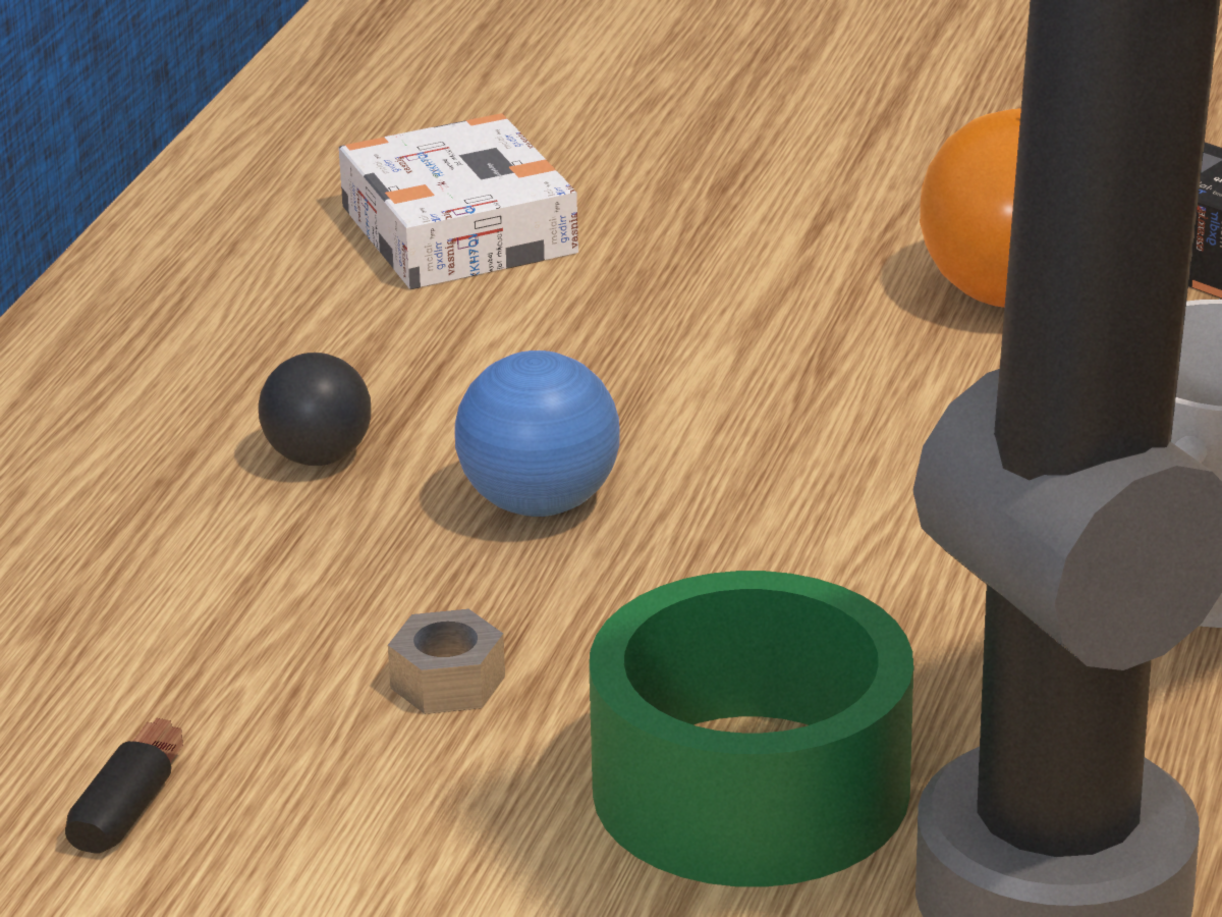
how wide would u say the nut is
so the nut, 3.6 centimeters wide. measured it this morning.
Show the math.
Actual size = 3.6 cm (given)
No estimate is needed, so the answer is 3.6 cm.
